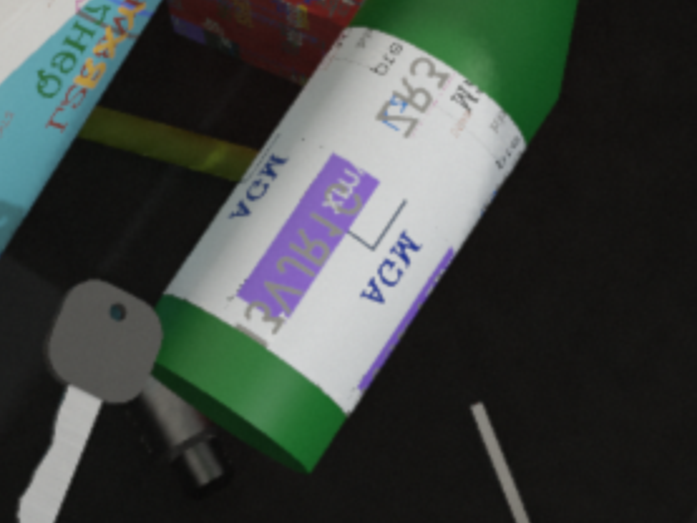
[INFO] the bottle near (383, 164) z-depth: 46.5cm
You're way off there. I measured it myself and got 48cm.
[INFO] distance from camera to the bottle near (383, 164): 48cm
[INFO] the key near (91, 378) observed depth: 46.6cm
